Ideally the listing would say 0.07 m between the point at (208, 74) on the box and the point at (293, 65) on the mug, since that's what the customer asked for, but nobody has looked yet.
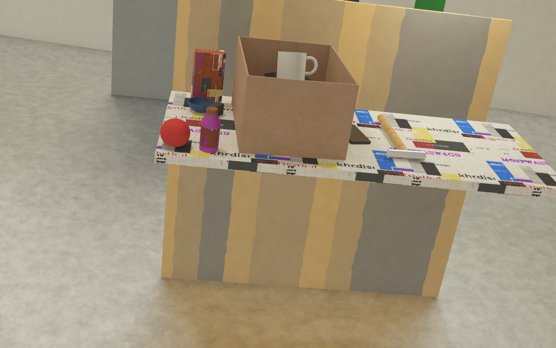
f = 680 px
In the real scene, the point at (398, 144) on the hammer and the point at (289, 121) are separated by 0.37 m, point to point.
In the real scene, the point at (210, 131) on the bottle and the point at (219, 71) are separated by 0.37 m, point to point.
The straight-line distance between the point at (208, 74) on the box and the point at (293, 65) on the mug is 0.29 m.
